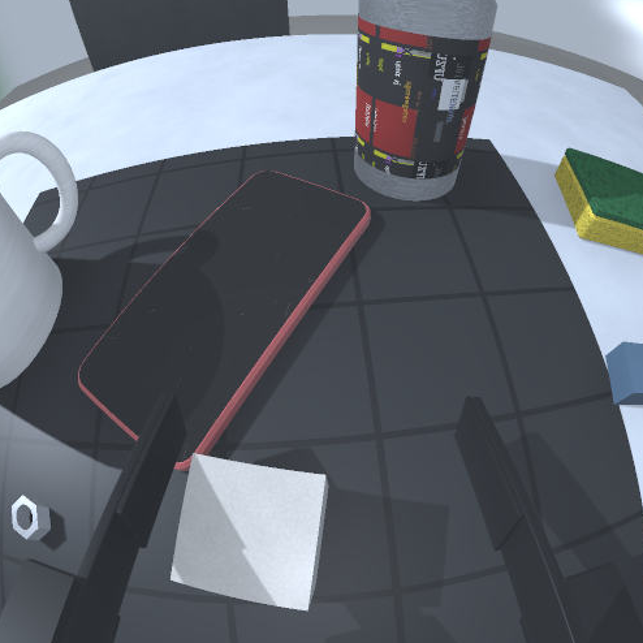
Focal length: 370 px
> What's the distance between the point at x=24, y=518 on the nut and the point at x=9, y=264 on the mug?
0.108 m.
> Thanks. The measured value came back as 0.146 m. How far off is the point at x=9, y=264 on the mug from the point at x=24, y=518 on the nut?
0.146 m.
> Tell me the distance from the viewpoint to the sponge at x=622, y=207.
0.203 m.
